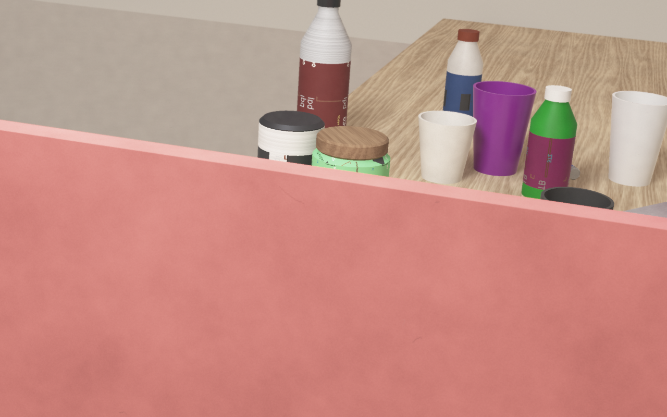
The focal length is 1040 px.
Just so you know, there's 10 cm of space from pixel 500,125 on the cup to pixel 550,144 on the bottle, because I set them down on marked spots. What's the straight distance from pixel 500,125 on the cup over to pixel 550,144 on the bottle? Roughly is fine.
10 cm
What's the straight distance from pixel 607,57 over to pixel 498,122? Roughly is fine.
roughly 99 cm
